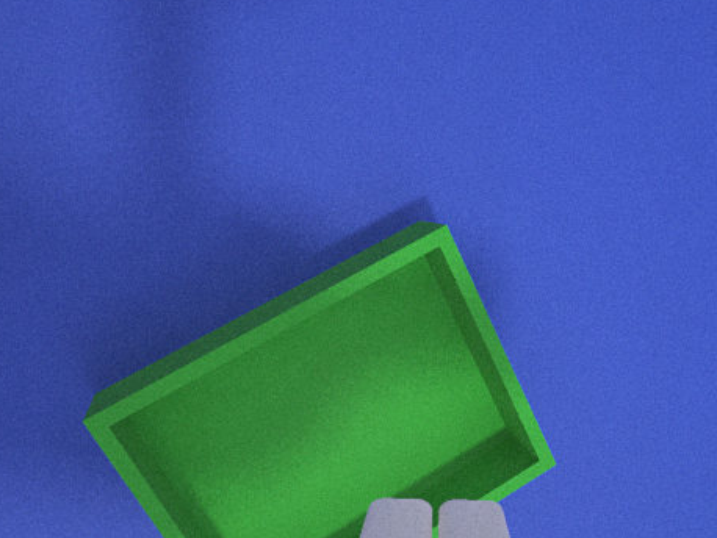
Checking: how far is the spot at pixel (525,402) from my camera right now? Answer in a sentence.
The camera is separated from the spot at pixel (525,402) by 18 cm.
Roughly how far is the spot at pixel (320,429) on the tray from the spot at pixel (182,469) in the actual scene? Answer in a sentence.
Between the spot at pixel (320,429) on the tray and the spot at pixel (182,469), the distance is 3.6 cm.
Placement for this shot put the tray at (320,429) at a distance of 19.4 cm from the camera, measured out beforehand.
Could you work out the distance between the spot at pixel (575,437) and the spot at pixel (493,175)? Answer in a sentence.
The spot at pixel (575,437) and the spot at pixel (493,175) are 8.6 cm apart.
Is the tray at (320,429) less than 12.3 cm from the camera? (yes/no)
no
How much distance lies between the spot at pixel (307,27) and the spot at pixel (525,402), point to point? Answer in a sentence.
The straight-line distance between the spot at pixel (307,27) and the spot at pixel (525,402) is 11.2 cm.
